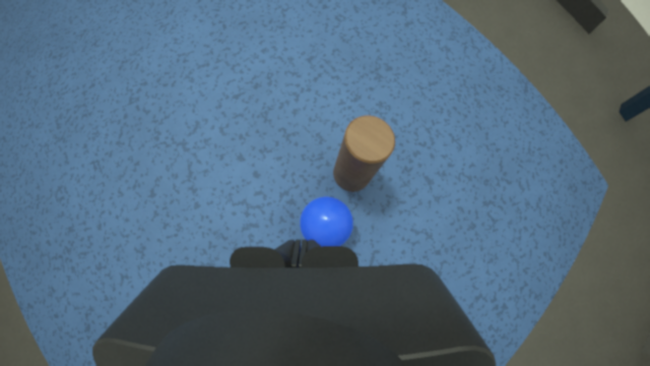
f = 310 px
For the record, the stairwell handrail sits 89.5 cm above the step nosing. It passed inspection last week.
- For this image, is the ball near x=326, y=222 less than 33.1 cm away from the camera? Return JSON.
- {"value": true}
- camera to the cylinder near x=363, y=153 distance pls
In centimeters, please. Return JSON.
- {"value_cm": 18.4}
